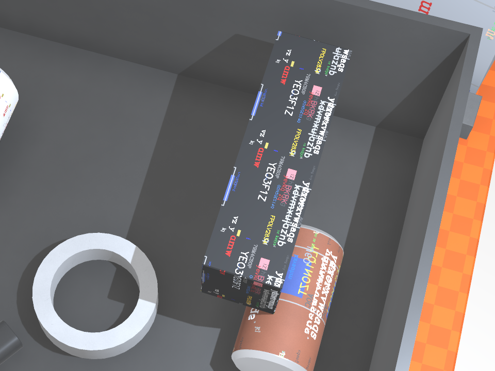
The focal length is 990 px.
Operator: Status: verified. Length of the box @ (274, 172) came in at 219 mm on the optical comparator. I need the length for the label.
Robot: 219 mm
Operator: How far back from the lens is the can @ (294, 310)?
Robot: 789 mm
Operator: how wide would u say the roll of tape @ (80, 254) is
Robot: 106 mm
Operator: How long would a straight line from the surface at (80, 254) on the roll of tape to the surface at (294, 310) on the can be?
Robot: 196 mm
